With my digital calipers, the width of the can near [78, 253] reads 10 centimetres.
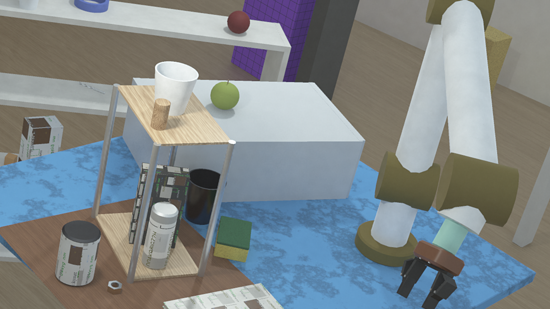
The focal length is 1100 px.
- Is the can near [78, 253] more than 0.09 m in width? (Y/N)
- Y
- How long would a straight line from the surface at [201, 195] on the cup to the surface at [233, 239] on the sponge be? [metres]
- I get 0.17 m.
